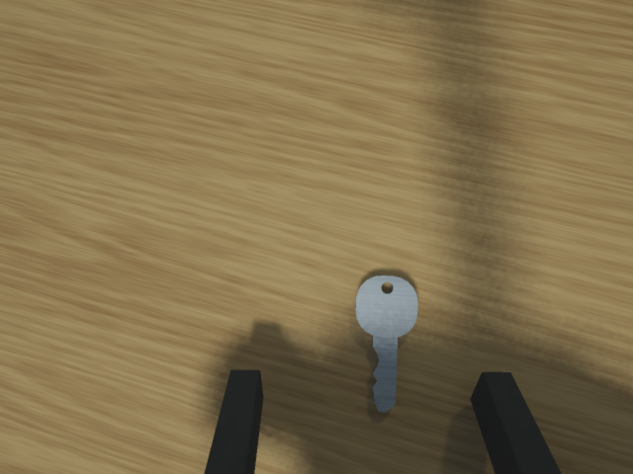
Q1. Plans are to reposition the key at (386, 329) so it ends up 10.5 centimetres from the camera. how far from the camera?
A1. Along the camera's viewing axis, the key at (386, 329) is 13.2 centimetres out.

